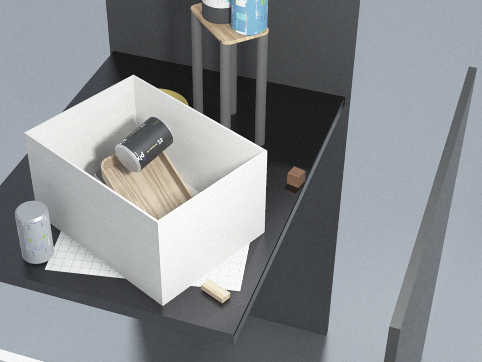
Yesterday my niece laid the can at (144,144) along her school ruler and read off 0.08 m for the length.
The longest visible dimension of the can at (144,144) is 0.08 m.
